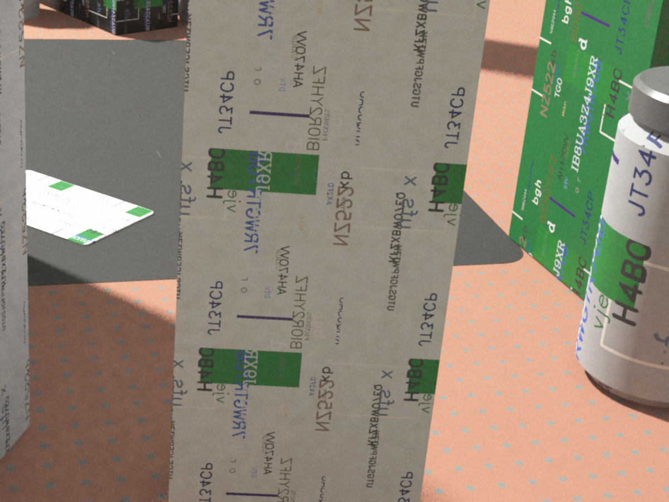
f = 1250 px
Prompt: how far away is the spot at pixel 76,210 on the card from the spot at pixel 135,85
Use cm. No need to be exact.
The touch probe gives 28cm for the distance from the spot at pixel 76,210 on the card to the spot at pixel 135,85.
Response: 28

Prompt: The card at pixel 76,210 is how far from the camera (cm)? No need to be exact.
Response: 81

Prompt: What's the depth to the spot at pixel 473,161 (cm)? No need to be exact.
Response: 97

